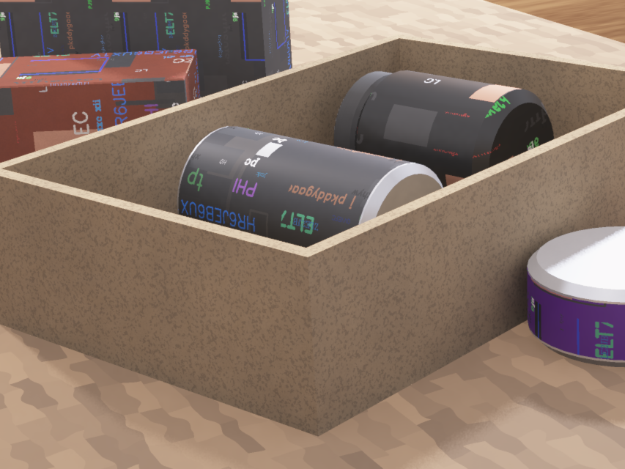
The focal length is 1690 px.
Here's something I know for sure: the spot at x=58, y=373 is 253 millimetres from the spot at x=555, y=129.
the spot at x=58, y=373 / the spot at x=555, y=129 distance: 253 millimetres
